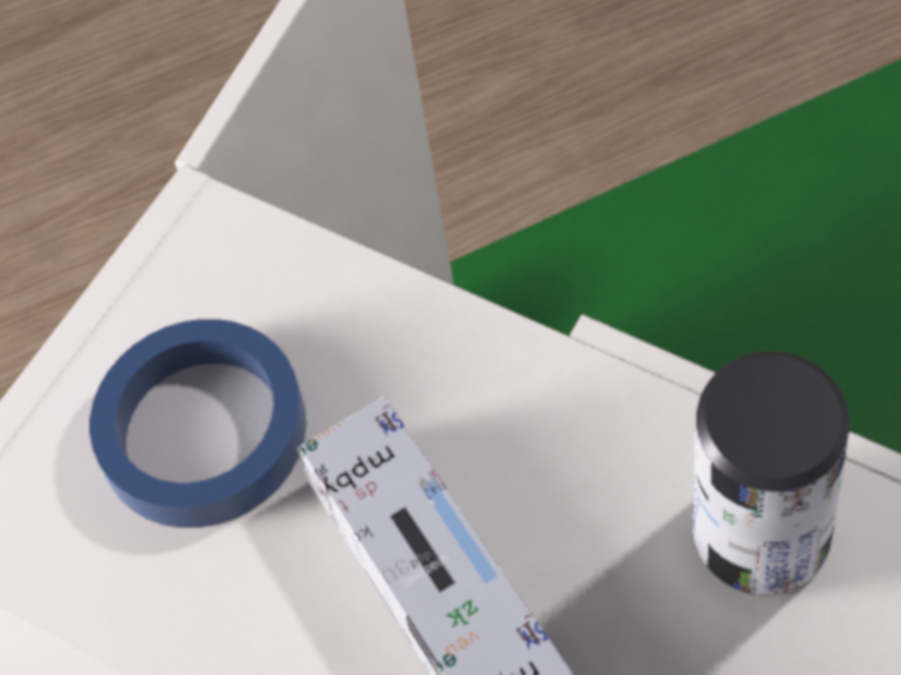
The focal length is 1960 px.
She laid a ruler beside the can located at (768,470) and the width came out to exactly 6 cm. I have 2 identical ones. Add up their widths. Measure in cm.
12

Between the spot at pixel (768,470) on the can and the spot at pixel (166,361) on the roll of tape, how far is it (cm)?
31.4

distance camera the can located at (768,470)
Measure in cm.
78.3

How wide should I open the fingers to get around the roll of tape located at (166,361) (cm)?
9.5

